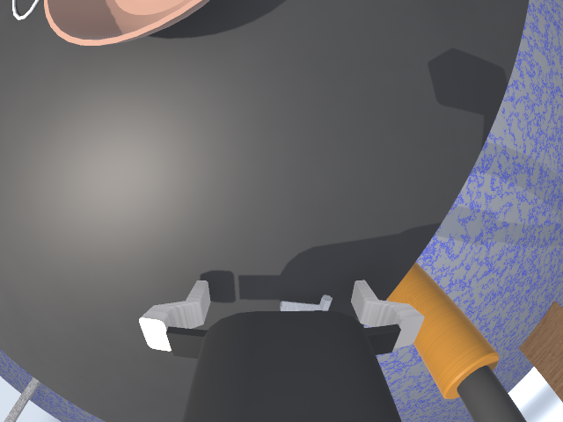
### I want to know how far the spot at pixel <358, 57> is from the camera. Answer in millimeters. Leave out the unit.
126

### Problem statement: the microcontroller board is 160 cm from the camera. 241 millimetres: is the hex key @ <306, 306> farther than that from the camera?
no

